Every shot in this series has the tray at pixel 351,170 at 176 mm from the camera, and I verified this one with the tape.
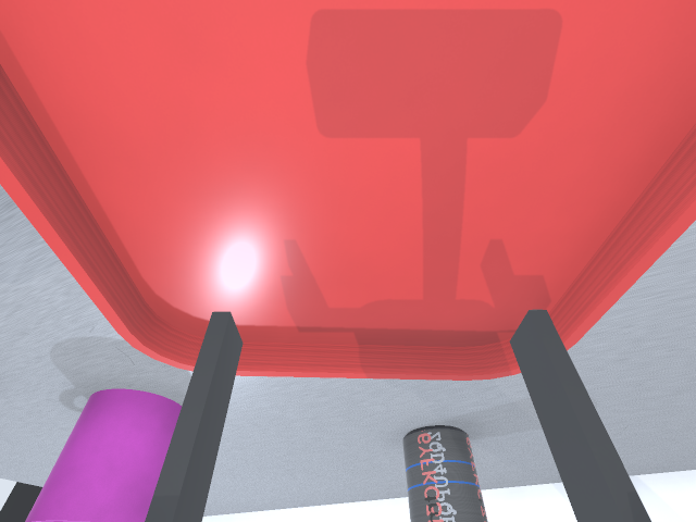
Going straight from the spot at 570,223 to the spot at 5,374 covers 503 mm.
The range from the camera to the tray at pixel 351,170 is 176 mm.
